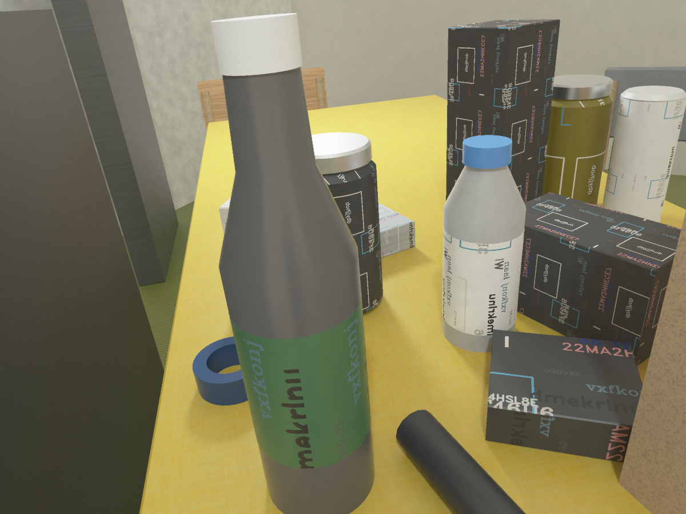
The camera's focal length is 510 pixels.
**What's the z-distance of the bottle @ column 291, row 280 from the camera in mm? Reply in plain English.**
Estimated at 194mm.

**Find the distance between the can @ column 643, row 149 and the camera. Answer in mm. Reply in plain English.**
Maybe 464mm.

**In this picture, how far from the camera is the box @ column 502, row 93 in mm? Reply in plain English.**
I'd say 450mm.

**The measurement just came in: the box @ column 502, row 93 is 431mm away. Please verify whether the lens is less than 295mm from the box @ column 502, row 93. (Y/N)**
N

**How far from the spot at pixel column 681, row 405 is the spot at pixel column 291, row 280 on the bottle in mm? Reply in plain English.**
It comes to 167mm.

